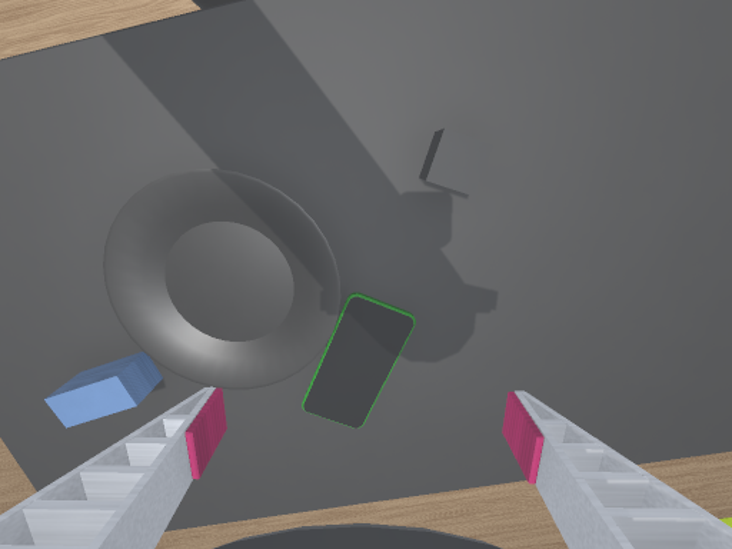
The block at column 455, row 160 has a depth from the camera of 259 millimetres.
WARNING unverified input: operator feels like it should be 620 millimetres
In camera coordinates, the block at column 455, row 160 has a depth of 259 millimetres.
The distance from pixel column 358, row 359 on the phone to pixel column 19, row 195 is 341 millimetres.
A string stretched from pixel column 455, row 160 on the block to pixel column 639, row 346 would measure 281 millimetres.
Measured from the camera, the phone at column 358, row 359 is 350 millimetres away.
